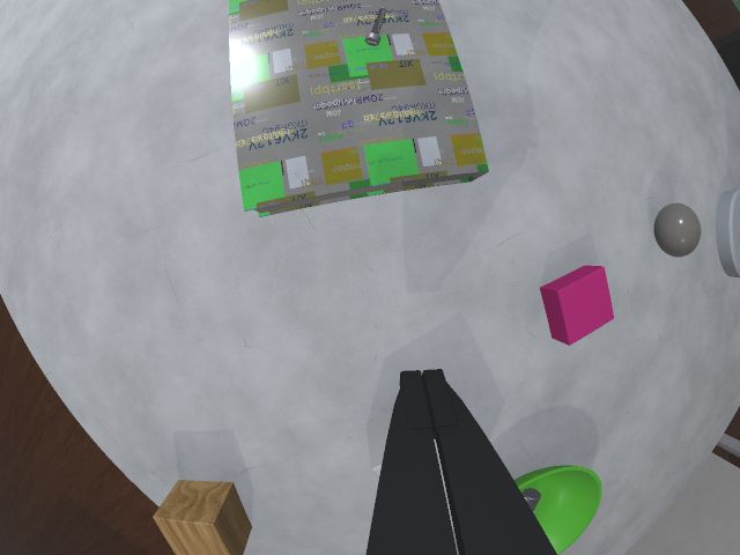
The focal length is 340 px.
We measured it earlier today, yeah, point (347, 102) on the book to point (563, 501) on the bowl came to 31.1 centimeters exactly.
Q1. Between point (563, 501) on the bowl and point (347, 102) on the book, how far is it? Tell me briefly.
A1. According to the information above, 31.1 centimeters.

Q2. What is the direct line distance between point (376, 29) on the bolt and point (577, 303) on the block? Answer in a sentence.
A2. I get 18.4 centimeters.

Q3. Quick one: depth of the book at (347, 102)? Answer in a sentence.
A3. The camera is 14.5 centimeters from the book at (347, 102).

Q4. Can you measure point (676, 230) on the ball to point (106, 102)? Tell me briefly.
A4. Straight line: 40.1 centimeters.

